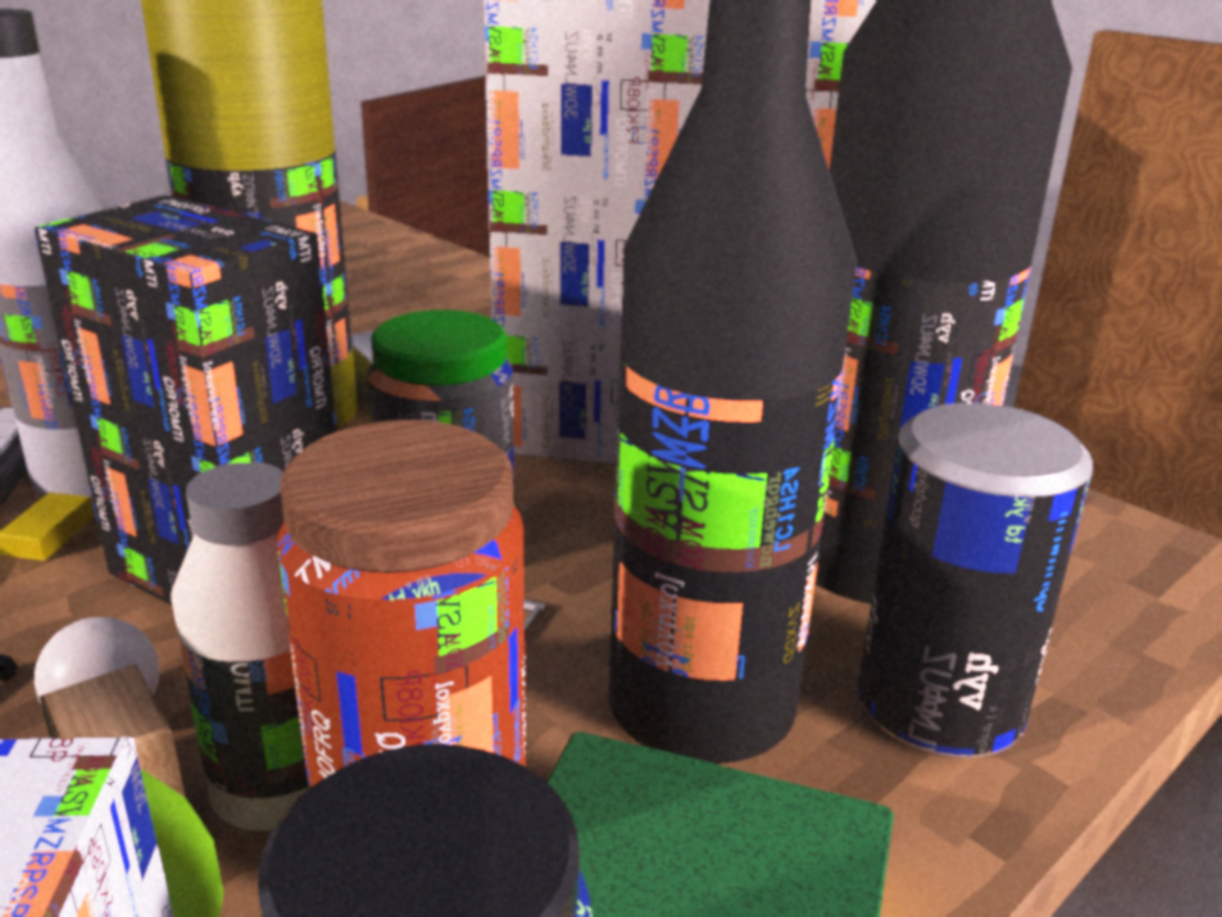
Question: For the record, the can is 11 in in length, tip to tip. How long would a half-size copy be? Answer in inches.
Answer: 5.5 in.

